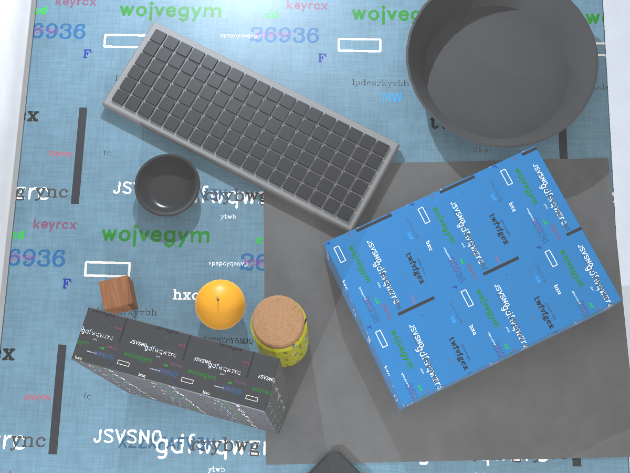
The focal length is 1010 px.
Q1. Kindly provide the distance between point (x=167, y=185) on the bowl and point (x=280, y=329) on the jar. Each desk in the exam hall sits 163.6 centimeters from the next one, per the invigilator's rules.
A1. 29.2 centimeters

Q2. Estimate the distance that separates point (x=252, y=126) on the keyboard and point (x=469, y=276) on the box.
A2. Straight line: 33.1 centimeters.

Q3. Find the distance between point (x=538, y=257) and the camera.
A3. 117.5 centimeters, roughly.

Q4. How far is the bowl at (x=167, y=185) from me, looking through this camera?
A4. I'd estimate 126.3 centimeters.

